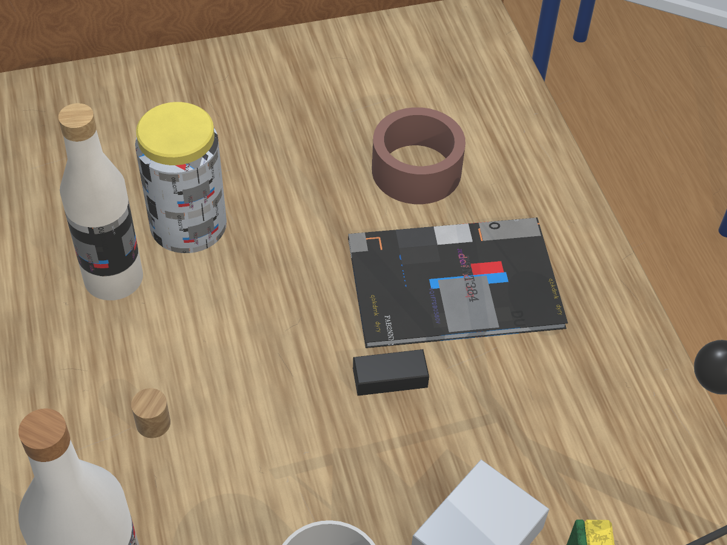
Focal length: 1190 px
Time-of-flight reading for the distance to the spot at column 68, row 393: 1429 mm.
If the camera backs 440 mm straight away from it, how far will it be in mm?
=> 1869
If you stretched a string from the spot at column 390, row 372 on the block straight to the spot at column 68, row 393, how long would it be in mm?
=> 386
